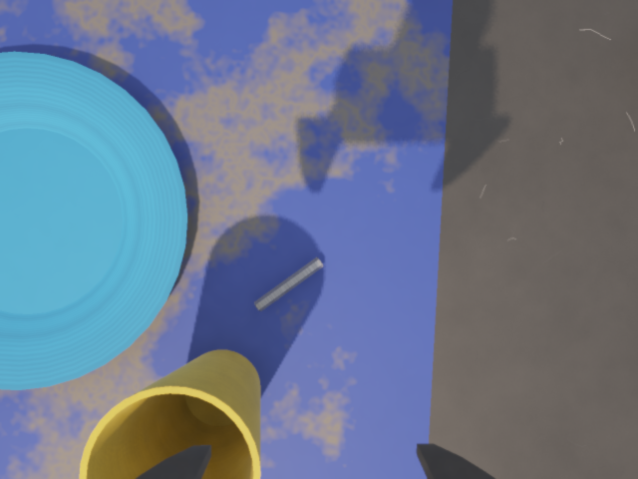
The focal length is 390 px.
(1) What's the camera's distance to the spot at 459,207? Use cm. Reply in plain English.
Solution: The distance between the lens and the spot at 459,207 is 28.1 centimetres.
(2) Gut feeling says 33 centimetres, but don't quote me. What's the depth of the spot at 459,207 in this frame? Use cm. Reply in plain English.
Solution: The scene depth at the spot at 459,207 is 28.1 centimetres.
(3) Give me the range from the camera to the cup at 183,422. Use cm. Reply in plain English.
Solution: Measured from the camera, the cup at 183,422 is 25.5 centimetres away.
